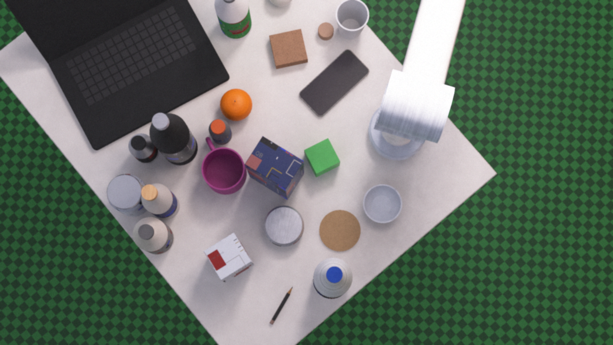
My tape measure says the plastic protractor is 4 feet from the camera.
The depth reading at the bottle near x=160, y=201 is 6.6 feet.
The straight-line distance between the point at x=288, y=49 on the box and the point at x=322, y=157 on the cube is 0.8 feet.
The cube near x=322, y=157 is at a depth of 7 feet.
